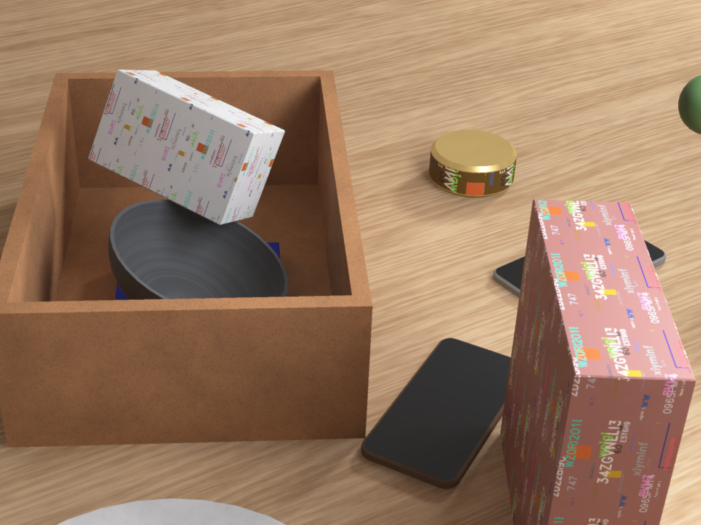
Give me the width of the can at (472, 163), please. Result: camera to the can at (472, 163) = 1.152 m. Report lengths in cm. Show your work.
Depth ~ 115.2 cm (given)
Endpoints: (429, 163), (515, 163)
Size in the image = 515 - 429 = 86 px
Focal length ~ 1170 px
Physical size = depth * size in the image / focal length = 115.2 * 86 / 1170 = 8.5 cm
